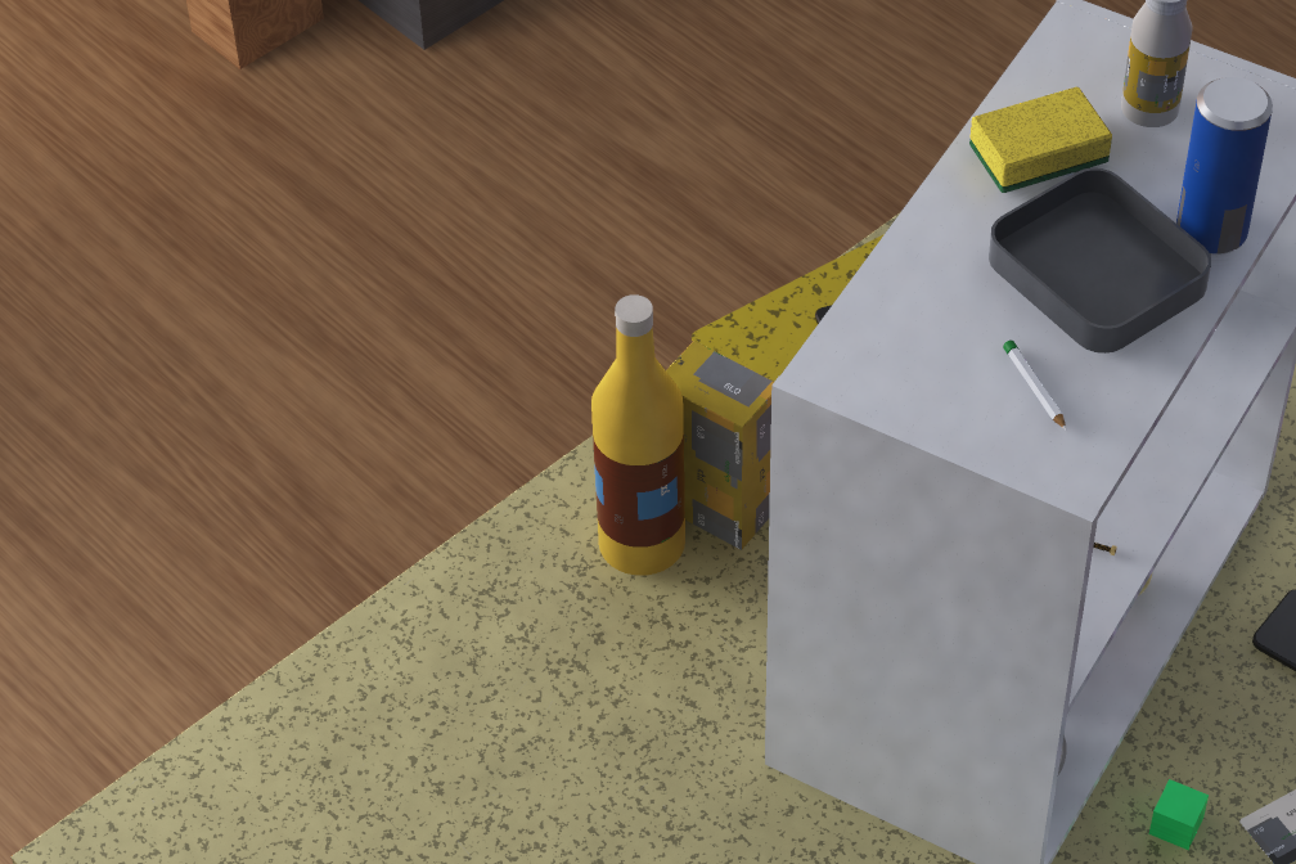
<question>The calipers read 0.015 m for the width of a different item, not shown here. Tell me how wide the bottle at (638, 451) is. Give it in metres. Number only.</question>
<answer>0.07</answer>
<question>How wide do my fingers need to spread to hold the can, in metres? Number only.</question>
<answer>0.05</answer>
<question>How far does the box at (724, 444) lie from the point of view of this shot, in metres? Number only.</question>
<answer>2.5</answer>
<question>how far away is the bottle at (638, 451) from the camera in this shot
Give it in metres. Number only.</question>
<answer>2.45</answer>
